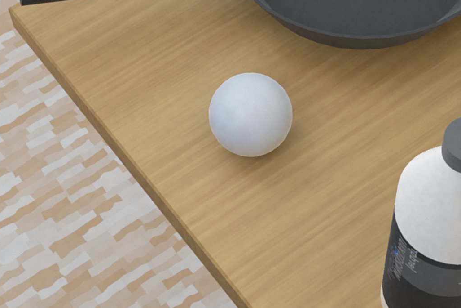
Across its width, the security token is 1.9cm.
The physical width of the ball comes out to 6.1cm.
